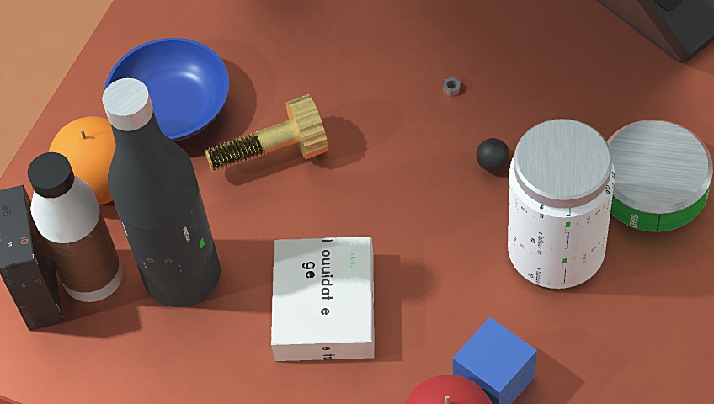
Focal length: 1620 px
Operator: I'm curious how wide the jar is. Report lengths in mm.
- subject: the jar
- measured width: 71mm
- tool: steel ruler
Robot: 71mm
